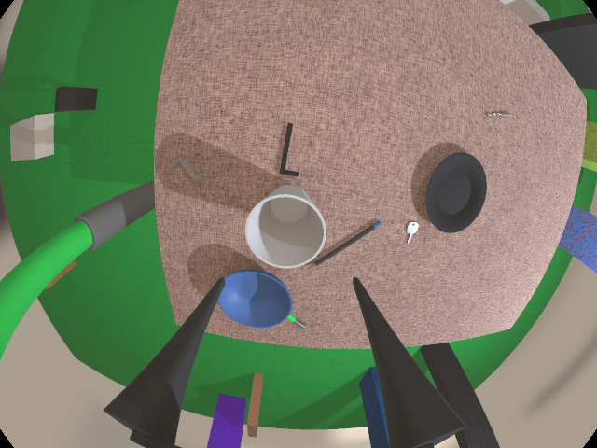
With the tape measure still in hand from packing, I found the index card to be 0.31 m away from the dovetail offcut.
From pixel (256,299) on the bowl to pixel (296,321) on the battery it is 0.09 m.
